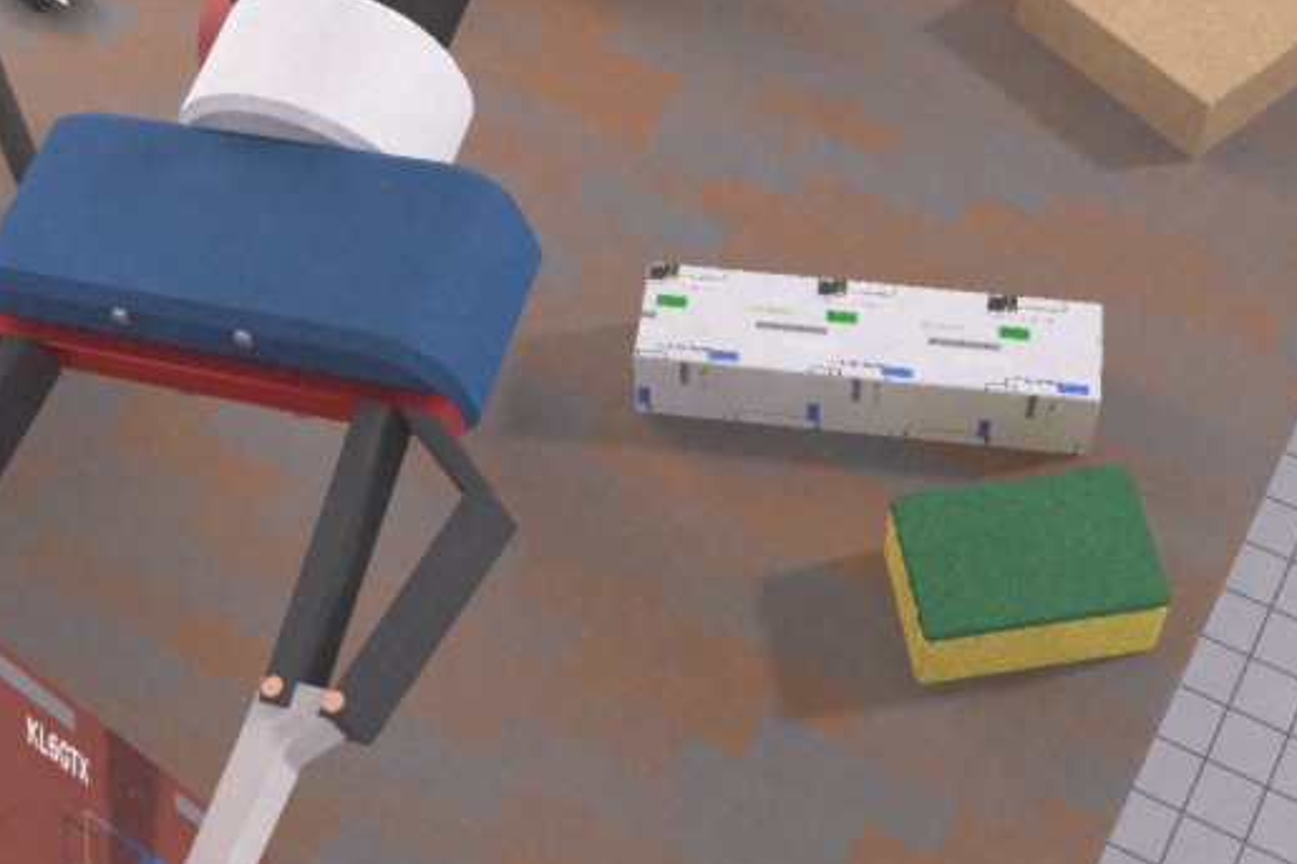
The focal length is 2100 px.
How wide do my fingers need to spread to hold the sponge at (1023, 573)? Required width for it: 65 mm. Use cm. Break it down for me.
Distance ≈ 75.7 cm
Endpoints: (1013, 480), (1041, 662)
Span in the image = sqrt((1041 - 1013)^2 + (662 - 480)^2) = 184 px
Actual span = distance * span in the image / focal length = 75.7 * 184 / 2100 = 6.6 cm
